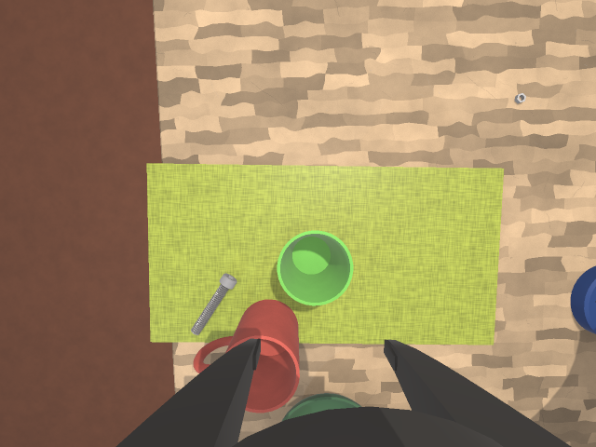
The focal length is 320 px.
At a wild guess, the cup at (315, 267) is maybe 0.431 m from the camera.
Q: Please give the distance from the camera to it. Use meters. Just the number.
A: 0.384
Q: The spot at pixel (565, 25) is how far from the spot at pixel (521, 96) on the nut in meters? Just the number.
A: 0.094
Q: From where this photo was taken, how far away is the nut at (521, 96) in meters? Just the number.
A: 0.375
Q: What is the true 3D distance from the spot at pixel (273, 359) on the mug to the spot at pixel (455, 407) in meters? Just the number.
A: 0.325
